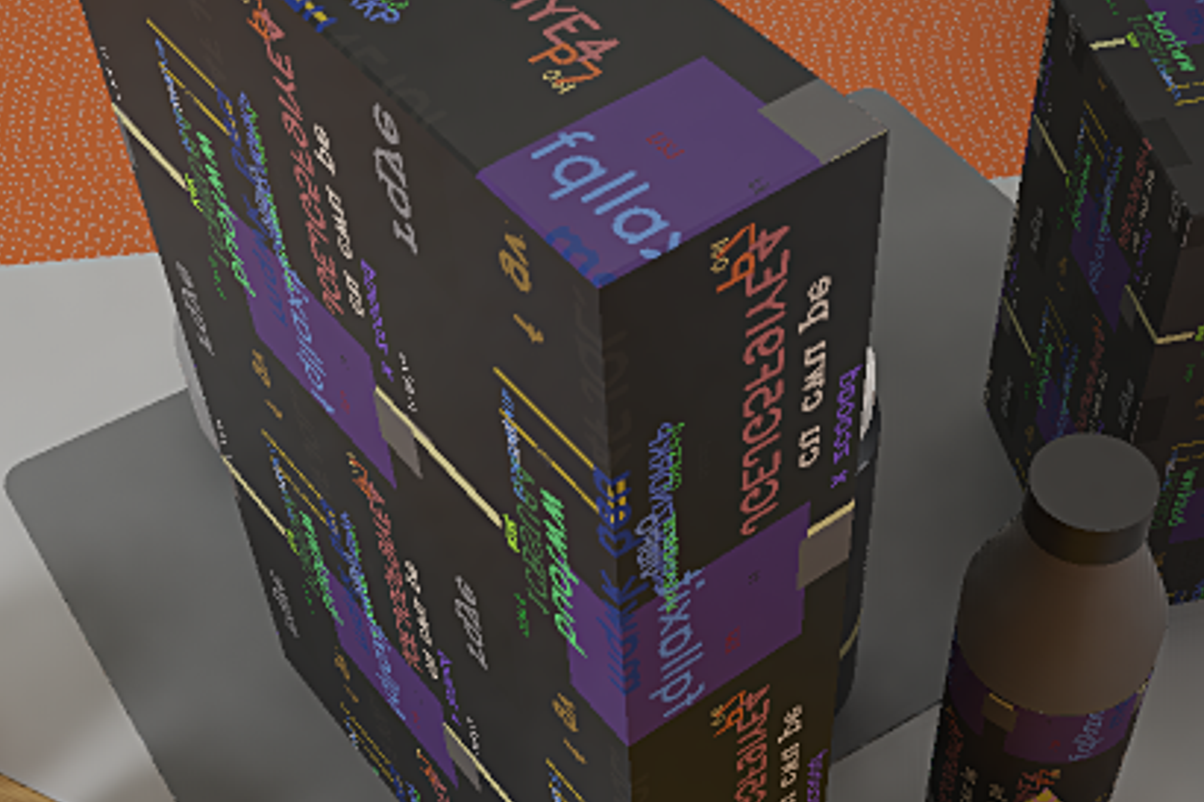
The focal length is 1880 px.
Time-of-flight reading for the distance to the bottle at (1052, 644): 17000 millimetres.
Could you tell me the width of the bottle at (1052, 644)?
48 millimetres.

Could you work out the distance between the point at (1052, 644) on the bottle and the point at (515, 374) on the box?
201 millimetres.

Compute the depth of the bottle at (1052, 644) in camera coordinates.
That 17000 millimetres doesn't fit this picture. I'd estimate 453 millimetres.

